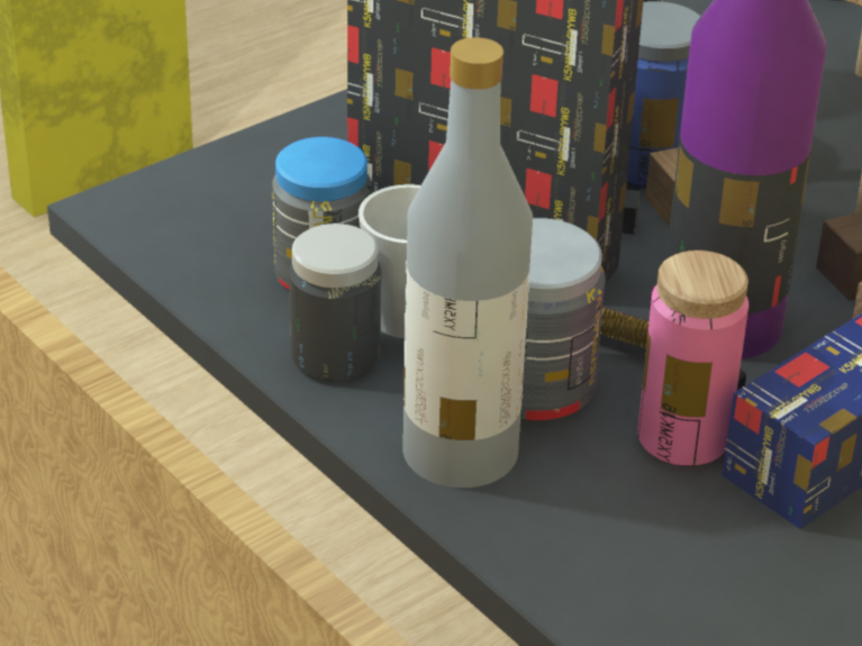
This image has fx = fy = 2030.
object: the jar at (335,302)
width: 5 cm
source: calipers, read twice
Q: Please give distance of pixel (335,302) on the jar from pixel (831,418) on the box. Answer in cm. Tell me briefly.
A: From pixel (335,302) on the jar to pixel (831,418) on the box it is 28 cm.
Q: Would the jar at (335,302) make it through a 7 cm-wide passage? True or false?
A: true
